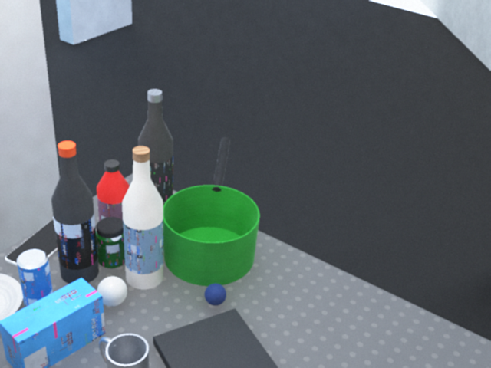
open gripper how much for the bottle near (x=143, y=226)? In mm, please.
73 mm
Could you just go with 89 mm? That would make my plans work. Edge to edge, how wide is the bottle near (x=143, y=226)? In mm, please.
73 mm
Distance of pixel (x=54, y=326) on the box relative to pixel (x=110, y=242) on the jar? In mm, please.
249 mm
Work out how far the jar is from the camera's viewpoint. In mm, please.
1292 mm
